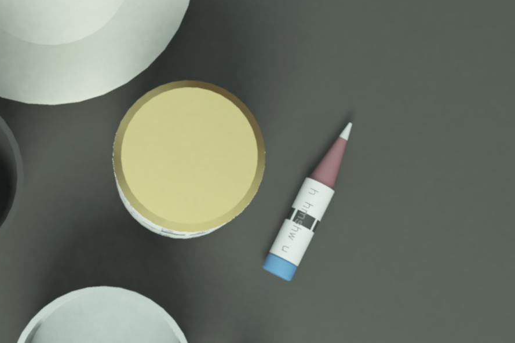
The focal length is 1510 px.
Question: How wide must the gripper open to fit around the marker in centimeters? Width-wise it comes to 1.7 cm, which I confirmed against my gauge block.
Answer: Based on your figure, 1.7 centimeters.

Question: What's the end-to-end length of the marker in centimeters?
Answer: 9.5 centimeters end to end.

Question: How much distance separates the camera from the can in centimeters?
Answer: Depth: 74.4 centimeters.

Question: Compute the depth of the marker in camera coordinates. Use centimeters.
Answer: The depth is 83.8 centimeters.

